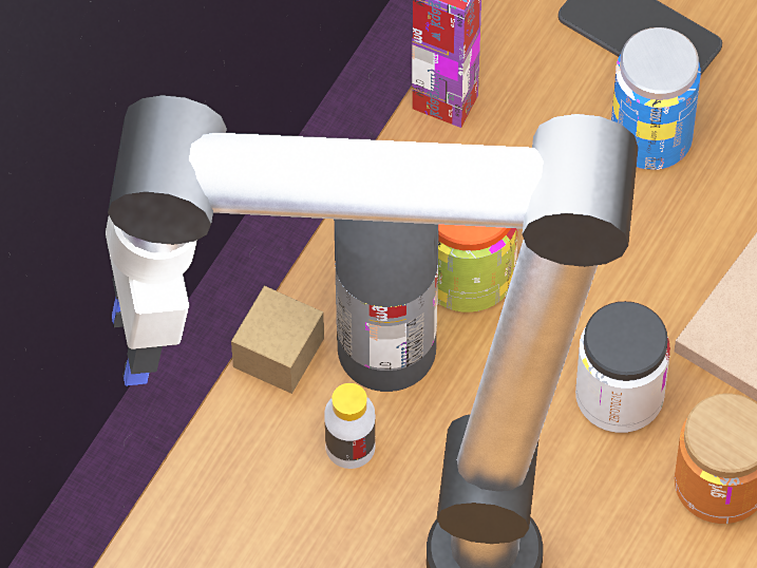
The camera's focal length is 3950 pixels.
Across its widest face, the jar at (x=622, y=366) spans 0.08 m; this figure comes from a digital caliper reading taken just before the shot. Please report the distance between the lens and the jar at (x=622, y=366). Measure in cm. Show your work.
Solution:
Real size = 8.0 cm (your figure)
Edge pixels: (578, 361), (666, 372)
Apparent size = sqrt((666 - 578)^2 + (372 - 361)^2) = 89 px
Distance = focal length * real size / apparent size = 3950 * 8.0 / 89 = 355.1 cm
